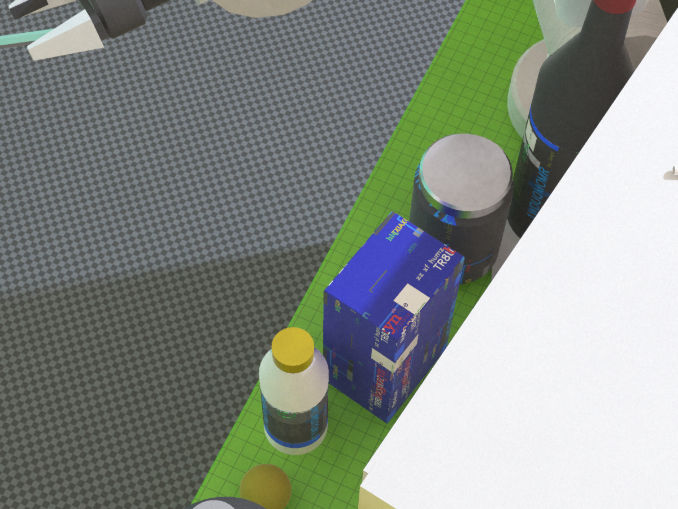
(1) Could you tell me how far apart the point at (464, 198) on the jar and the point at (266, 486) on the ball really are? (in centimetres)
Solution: 26.6
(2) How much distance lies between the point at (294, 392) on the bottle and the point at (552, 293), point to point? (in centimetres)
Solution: 24.2
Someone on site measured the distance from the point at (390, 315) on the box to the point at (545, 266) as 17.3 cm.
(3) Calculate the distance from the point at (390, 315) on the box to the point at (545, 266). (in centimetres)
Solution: 17.3
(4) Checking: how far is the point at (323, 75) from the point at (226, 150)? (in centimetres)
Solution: 21.4
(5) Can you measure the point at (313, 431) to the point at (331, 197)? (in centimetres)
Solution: 101.8
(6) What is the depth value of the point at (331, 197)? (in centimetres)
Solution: 199.2
